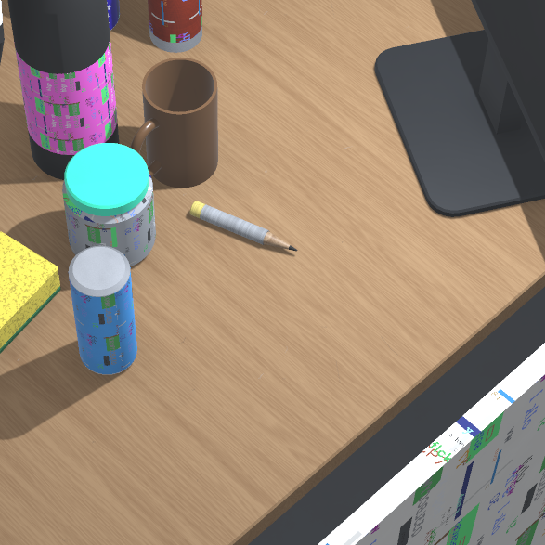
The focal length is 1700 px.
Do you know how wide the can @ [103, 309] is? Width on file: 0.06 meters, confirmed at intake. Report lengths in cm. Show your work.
True span = 6.0 cm (your figure)
So the width is 6.0 cm.
